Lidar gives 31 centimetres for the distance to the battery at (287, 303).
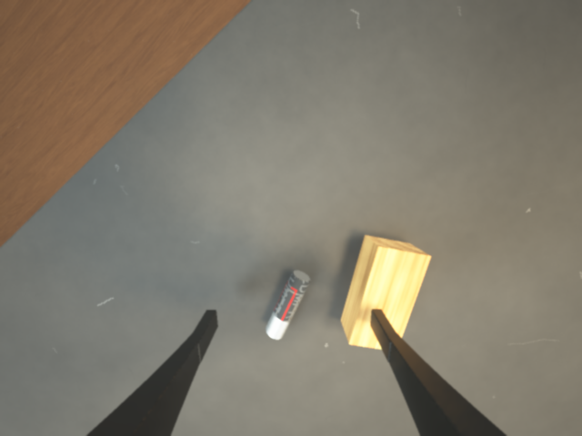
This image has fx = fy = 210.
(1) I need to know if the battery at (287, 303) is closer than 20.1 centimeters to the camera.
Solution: nope
